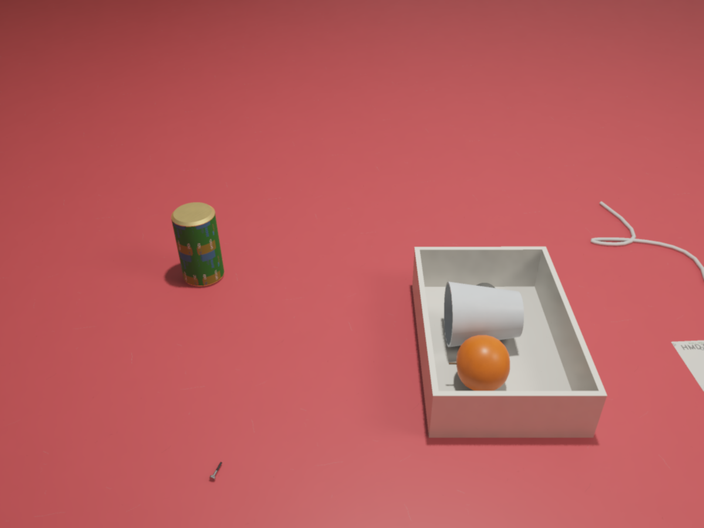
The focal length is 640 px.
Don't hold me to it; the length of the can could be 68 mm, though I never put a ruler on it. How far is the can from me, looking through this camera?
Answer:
978 mm
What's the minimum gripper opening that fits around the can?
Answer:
64 mm
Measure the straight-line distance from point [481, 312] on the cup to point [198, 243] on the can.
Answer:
434 mm
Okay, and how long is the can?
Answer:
133 mm
